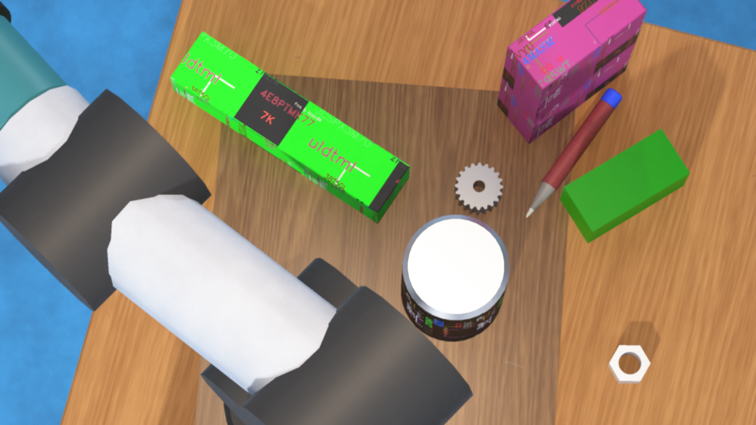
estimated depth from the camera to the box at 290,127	7 feet
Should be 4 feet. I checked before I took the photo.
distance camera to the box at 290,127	4 feet
